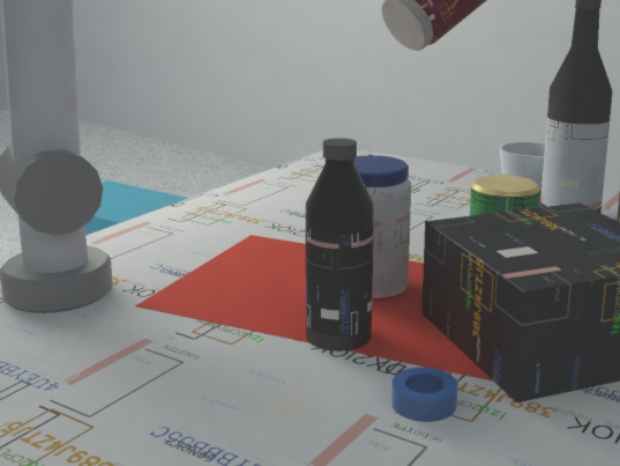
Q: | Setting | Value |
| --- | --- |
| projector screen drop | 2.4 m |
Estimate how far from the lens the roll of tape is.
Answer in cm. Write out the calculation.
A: True size ≈ 5.1 cm
Edges: (391, 394), (456, 394)
Size in pixels = 456 - 391 = 65 px
Focal length ≈ 850 px
Depth = focal length × true size / size in pixels = 850 × 5.1 / 65 = 66.7 cm
